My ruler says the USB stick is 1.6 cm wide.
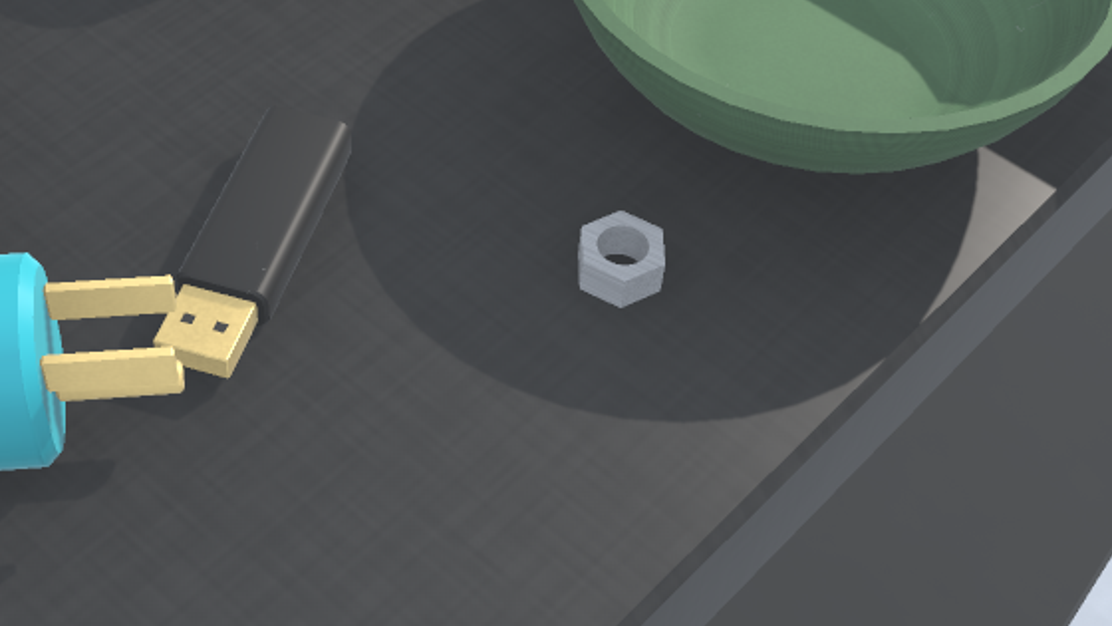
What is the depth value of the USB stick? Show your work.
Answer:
Actual size = 1.6 cm (as stated)
Opposite edges: (209, 217), (296, 261)
Size in pixels = sqrt((296 - 209)**2 + (261 - 217)**2) = 97 px
Focal length ~ 1740 px
Distance from the camera = focal length * actual size / size in pixels = 1740 * 1.6 / 97 = 28.7 cm
